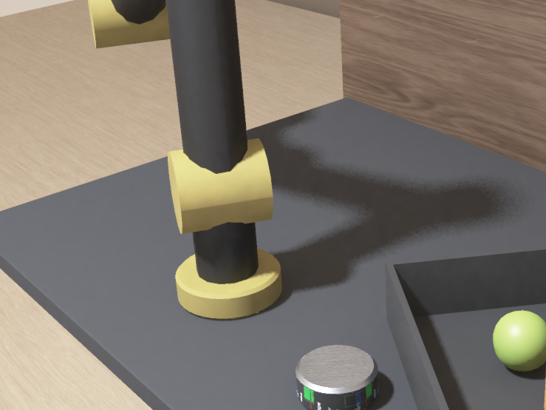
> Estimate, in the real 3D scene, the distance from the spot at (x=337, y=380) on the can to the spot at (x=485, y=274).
I get 247 mm.
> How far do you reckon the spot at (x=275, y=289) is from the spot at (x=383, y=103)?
Looks like 648 mm.
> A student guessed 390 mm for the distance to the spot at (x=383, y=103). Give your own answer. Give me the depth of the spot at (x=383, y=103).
Looks like 1807 mm.
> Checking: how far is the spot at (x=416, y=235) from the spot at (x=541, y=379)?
Looks like 350 mm.
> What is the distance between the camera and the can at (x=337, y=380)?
1052 mm from the camera.
